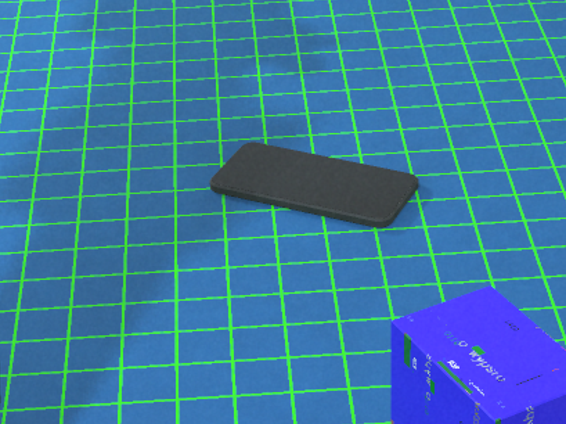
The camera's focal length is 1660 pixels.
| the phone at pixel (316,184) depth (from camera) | 127.1 centimeters |
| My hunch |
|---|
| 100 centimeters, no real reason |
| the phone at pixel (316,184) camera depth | 127.1 centimeters |
